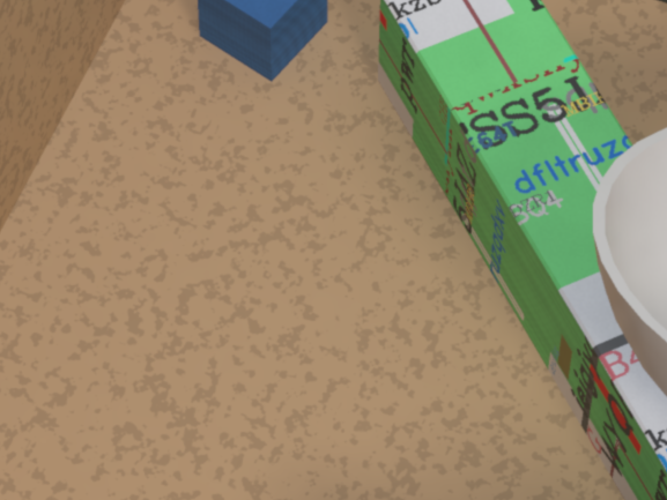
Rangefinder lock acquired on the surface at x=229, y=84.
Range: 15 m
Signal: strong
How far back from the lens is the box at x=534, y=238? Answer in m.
0.809 m
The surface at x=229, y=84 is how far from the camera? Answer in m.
It looks closer to 0.887 m, so I'd double-check that 15 m.
